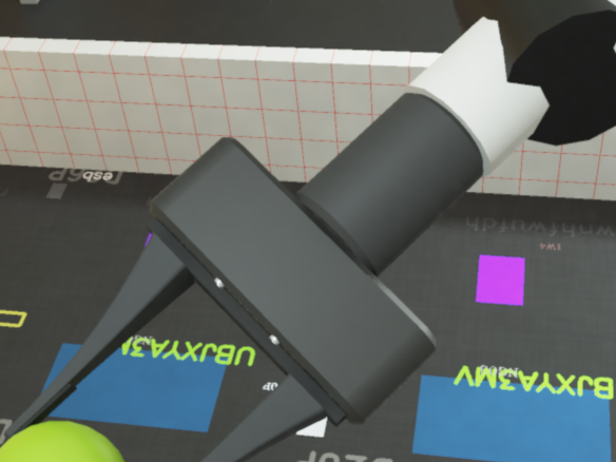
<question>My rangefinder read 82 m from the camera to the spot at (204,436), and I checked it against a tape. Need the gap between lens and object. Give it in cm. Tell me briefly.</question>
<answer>It looks closer to 81.9 cm, so I'd double-check that 82 m.</answer>
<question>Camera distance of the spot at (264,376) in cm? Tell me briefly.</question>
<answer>85.7 cm or so.</answer>
